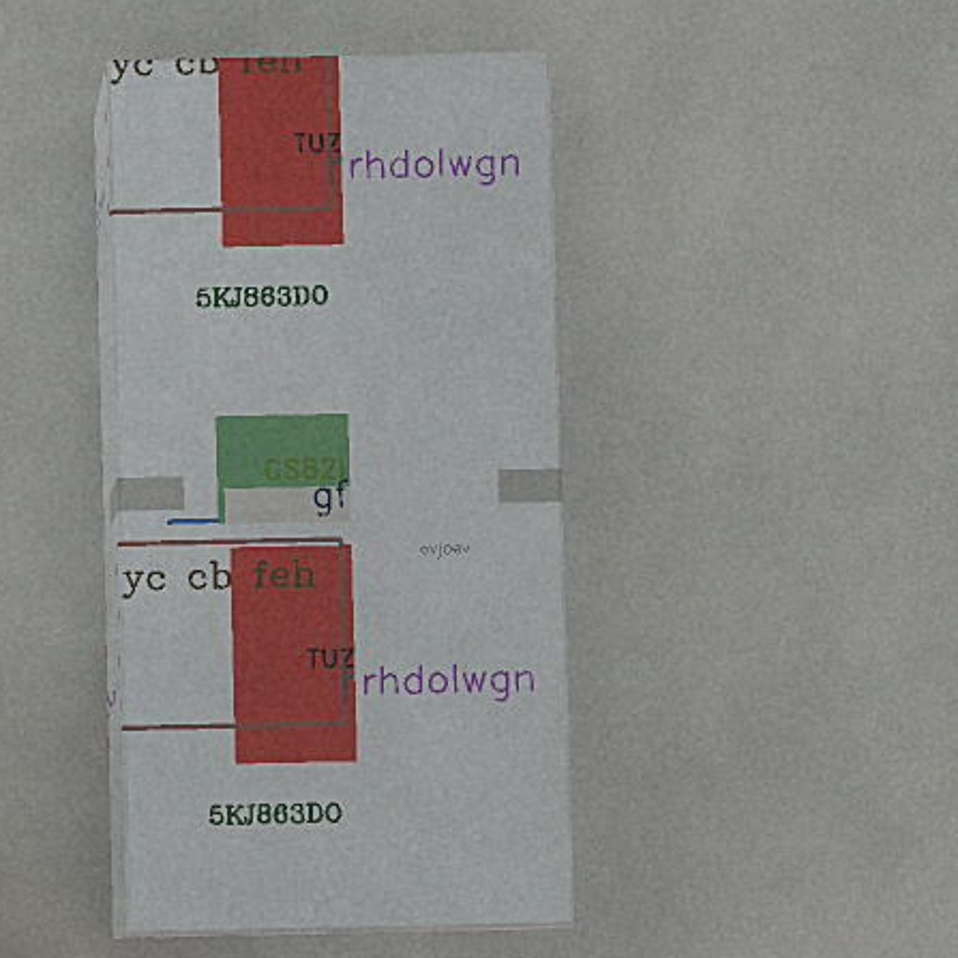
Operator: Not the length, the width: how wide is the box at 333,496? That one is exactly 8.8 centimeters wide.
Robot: 8.8 centimeters.
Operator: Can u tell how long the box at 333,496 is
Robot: 16.9 centimeters.
